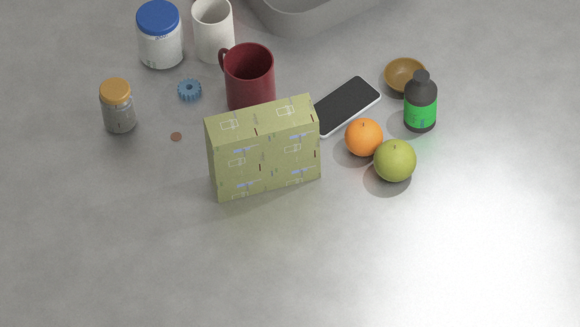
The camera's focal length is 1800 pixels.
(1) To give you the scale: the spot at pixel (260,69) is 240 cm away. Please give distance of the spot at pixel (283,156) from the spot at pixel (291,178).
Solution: 5 cm
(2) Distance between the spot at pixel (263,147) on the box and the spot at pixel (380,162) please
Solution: 16 cm
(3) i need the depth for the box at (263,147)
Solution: 224 cm
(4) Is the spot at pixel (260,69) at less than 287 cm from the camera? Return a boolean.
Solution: true
